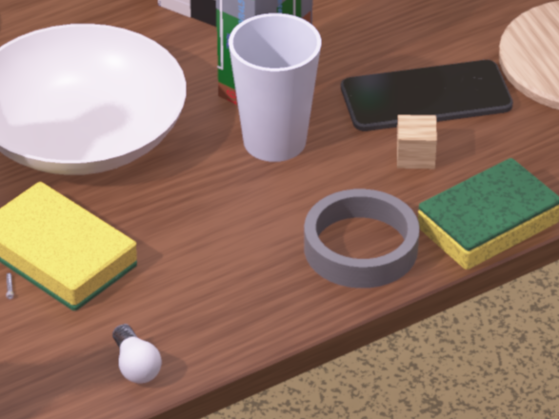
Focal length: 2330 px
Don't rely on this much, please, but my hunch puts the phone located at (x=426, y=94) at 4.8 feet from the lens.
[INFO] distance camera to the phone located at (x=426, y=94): 6.8 feet.
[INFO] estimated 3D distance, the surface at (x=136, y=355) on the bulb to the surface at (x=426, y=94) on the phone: 1.4 feet.
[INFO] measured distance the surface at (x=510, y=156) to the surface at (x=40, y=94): 1.4 feet.
